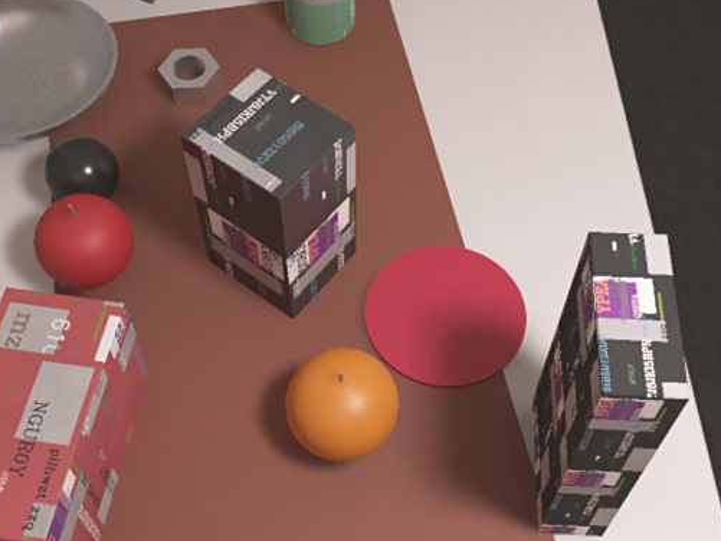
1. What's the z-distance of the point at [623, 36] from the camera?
Roughly 192.5 centimetres.
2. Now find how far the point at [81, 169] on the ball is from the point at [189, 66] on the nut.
Roughly 13.9 centimetres.
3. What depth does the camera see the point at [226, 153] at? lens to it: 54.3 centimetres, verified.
54.3 centimetres.
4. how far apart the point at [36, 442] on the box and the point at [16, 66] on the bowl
Roughly 35.3 centimetres.
